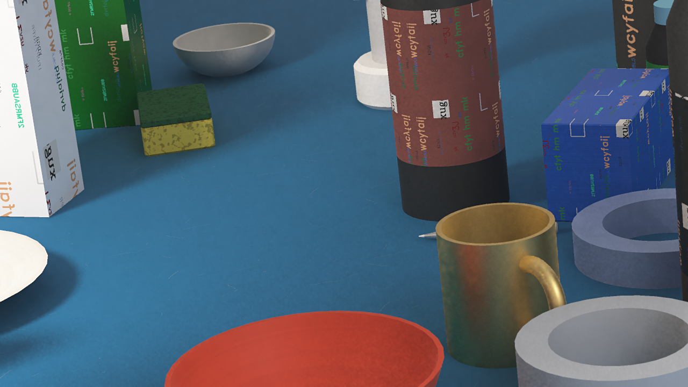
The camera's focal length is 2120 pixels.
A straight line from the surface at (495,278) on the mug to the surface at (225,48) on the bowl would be 76 centimetres long.
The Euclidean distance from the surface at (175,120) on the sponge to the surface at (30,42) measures 17 centimetres.
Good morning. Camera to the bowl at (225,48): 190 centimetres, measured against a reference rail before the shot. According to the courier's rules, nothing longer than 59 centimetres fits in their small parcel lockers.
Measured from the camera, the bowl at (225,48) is 190 centimetres away.
